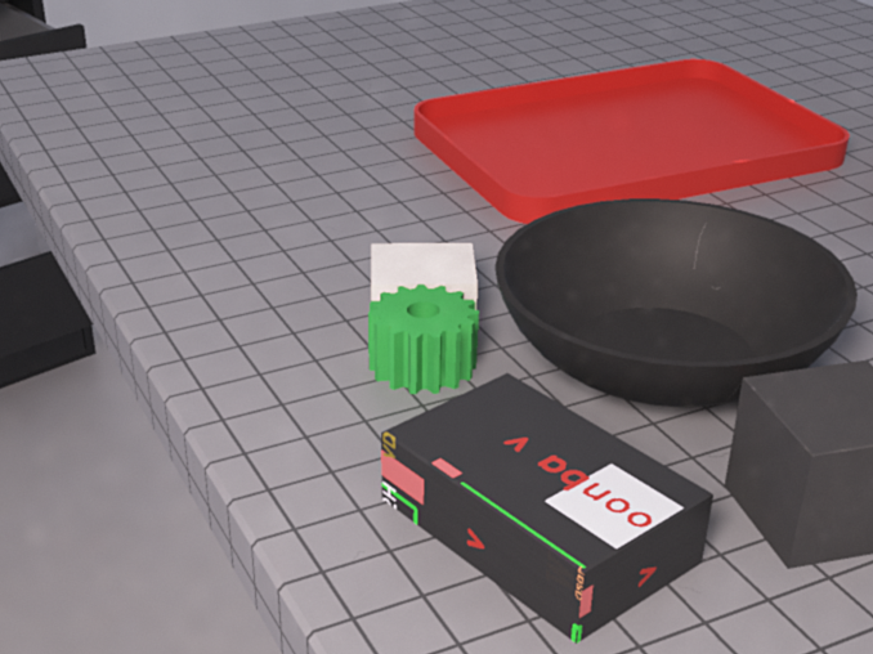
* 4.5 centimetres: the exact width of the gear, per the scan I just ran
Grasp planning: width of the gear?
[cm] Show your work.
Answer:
True size ≈ 4.5 cm (your figure)
There's nothing to calculate: the width is 4.5 cm.
